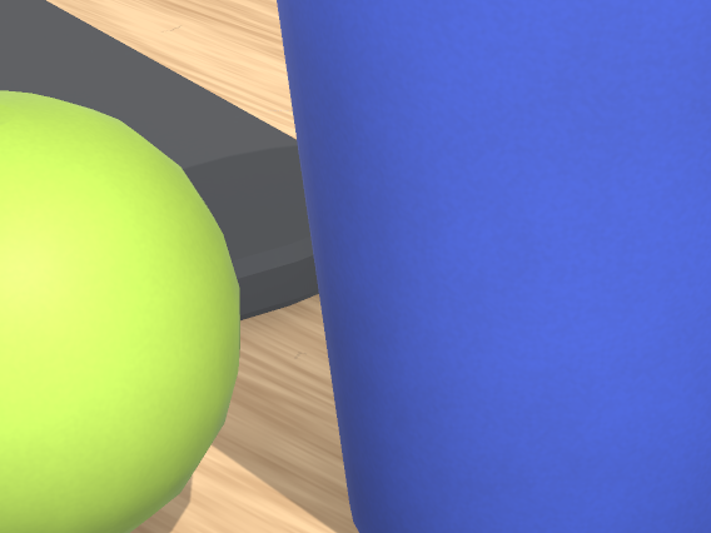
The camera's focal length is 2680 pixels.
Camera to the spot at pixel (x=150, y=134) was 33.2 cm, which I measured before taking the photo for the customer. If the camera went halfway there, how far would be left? 16.6 cm
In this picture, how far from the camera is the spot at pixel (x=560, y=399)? 23.3 cm
